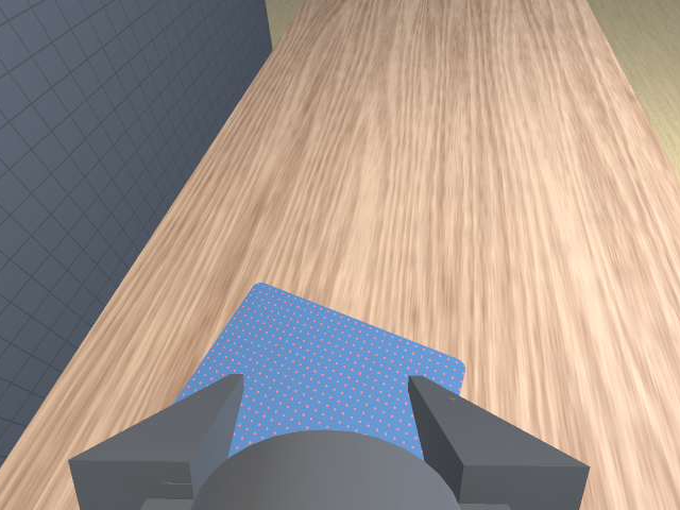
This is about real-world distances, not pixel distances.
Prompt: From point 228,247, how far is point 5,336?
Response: About 380 mm.

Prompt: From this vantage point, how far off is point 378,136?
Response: About 689 mm.

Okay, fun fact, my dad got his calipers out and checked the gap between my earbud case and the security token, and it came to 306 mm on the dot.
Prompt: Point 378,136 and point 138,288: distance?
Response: About 480 mm.

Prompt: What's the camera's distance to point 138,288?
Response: About 491 mm.

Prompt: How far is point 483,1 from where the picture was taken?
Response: About 1059 mm.

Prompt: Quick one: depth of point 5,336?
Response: About 540 mm.

